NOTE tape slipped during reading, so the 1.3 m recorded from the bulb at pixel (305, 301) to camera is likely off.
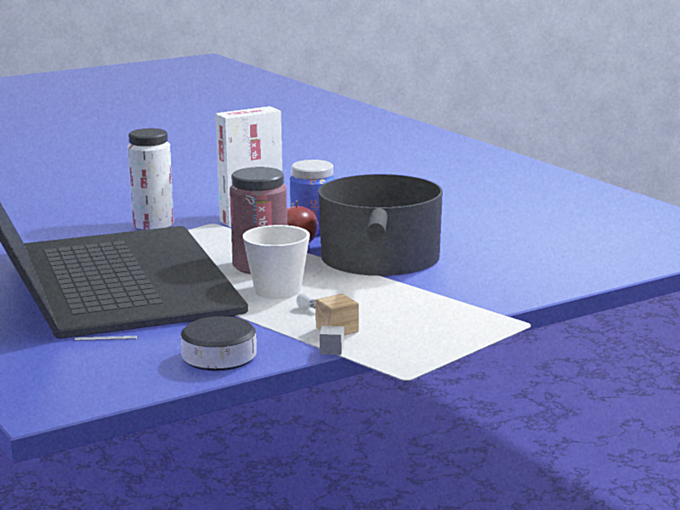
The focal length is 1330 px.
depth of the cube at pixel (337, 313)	1.56 m
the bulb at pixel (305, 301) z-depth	1.64 m
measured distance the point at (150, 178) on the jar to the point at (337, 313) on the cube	0.5 m
